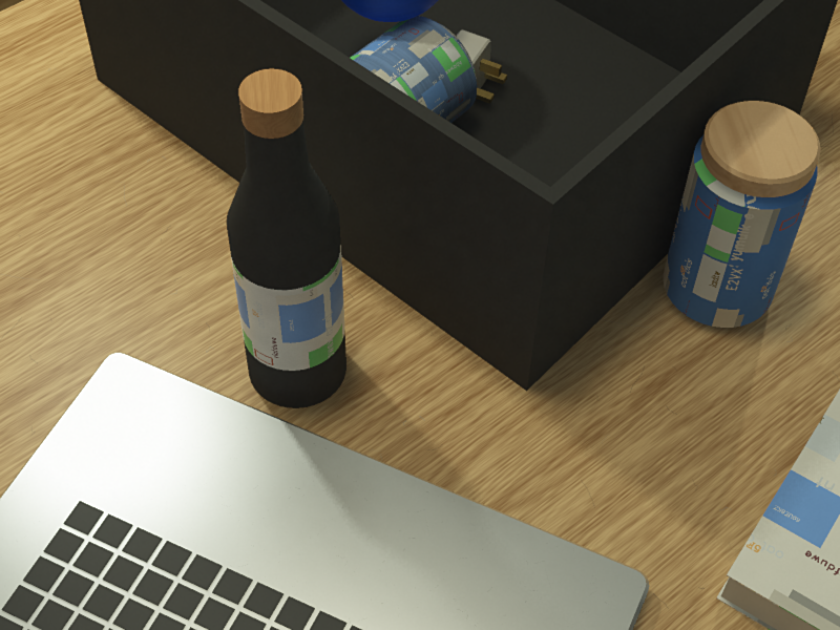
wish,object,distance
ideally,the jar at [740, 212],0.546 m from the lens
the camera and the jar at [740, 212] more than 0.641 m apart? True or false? true
